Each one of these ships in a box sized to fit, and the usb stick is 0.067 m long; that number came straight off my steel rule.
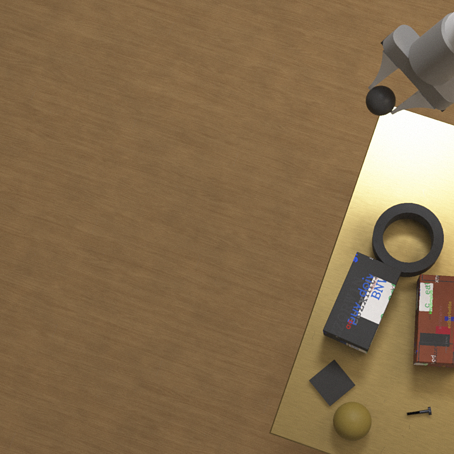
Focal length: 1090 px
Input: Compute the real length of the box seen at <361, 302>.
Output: The true length of the box seen at <361, 302>, not its pixel size, is 0.13 m.
